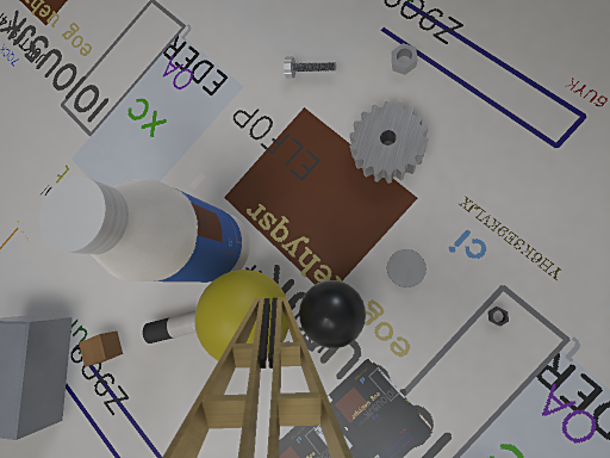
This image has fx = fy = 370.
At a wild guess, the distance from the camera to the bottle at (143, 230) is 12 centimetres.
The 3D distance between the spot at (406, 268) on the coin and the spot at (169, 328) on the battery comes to 16.1 centimetres.
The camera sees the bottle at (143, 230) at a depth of 15.8 centimetres.
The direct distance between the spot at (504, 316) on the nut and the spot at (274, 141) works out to 18.7 centimetres.
